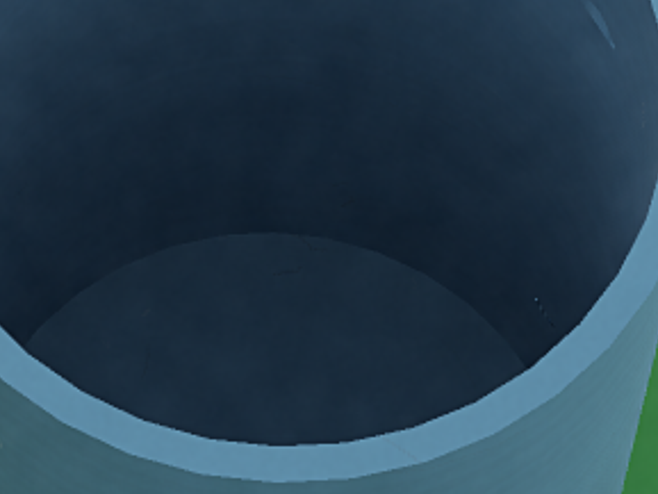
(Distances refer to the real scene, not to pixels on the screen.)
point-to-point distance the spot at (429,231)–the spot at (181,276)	1 in
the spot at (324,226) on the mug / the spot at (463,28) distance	2 in
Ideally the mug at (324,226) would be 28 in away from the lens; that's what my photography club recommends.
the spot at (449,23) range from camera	17 in
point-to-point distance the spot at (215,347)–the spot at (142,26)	2 in
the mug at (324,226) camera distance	19 in
